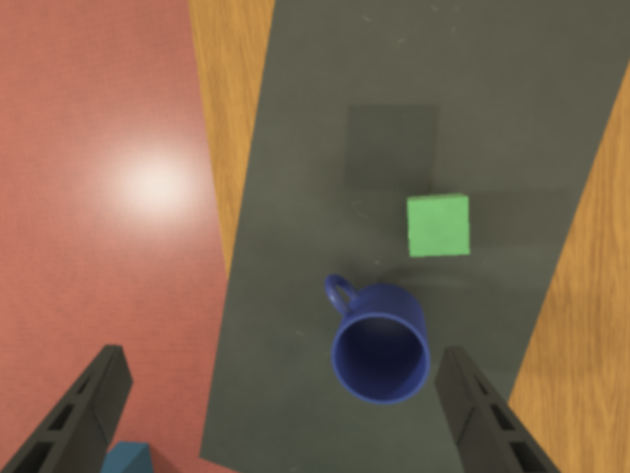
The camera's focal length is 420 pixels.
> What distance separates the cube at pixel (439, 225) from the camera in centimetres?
Approx. 36.5 centimeters
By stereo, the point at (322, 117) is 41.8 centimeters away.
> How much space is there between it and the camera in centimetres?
41.8 centimeters
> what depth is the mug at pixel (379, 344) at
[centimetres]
Approx. 43.9 centimeters
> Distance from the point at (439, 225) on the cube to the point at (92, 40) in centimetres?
Approx. 146.1 centimeters
